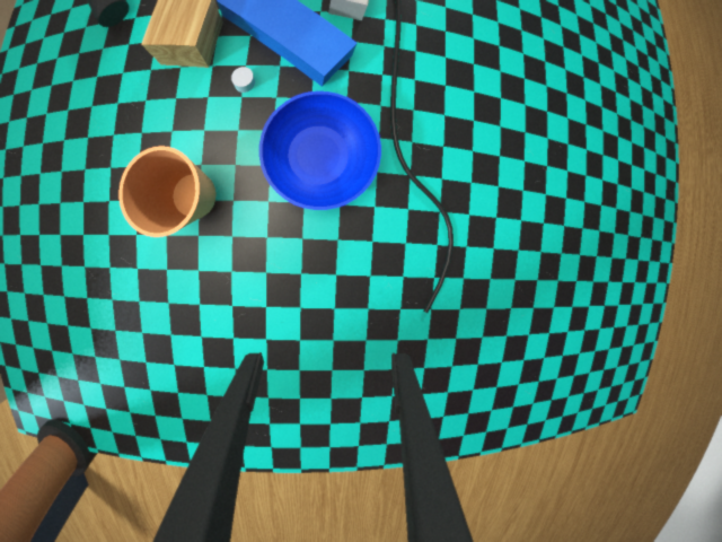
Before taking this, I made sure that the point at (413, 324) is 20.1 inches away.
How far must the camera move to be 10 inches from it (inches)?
10.1 inches

